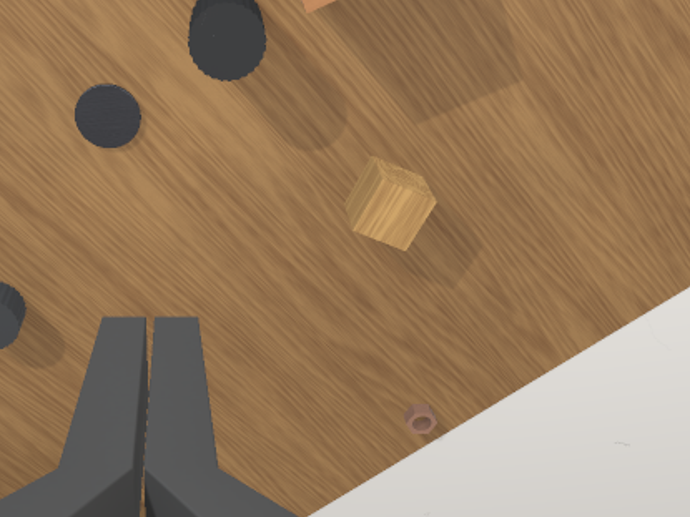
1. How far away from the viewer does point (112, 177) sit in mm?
About 302 mm.
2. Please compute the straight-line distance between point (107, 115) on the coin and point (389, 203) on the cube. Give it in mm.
About 111 mm.
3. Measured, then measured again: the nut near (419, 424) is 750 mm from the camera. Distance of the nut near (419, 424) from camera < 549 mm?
No.
